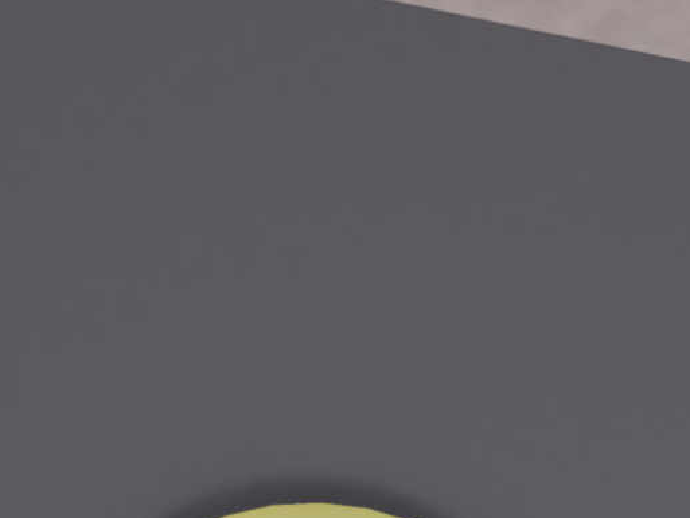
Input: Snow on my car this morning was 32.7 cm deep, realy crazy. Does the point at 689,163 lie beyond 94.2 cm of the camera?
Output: no
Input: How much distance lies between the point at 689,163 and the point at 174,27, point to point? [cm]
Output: ~21.4 cm
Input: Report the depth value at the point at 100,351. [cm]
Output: ~80.4 cm
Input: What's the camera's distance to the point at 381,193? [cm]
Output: ~81.6 cm
